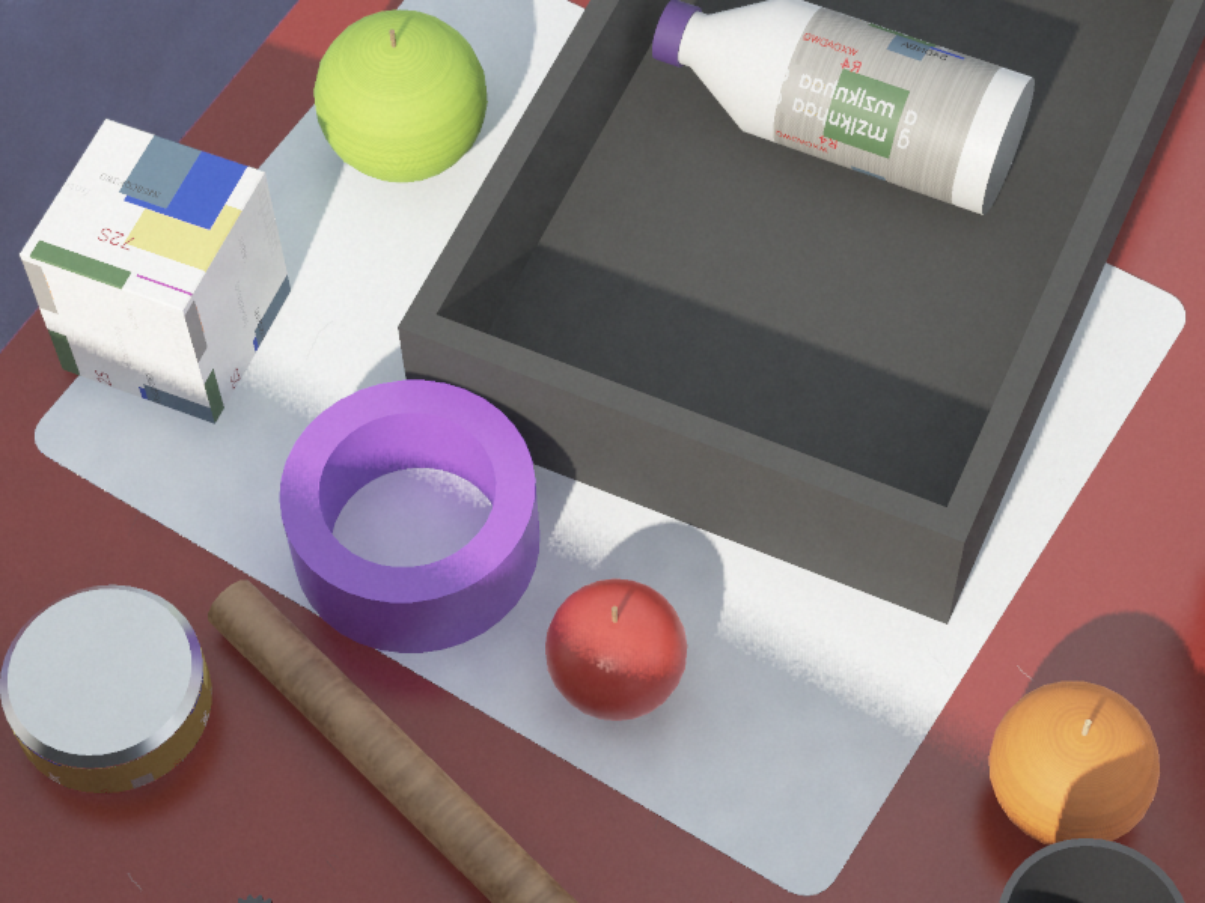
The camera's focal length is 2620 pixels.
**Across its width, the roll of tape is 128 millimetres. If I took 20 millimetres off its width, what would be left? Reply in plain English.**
That comes to 108 millimetres.

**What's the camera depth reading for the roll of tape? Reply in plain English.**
1396 millimetres from the camera.

